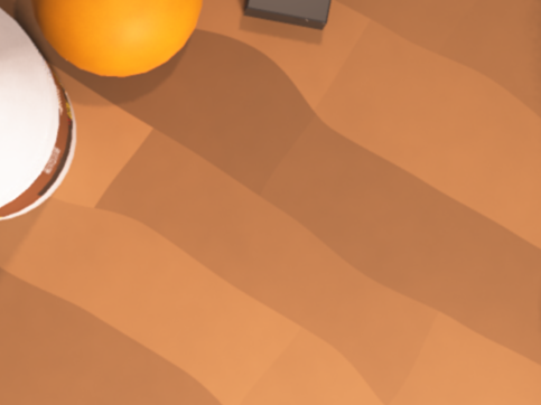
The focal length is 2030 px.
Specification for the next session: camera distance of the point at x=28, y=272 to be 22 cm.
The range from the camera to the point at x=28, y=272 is 101 cm.
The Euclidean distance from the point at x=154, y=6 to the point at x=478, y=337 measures 23.6 cm.
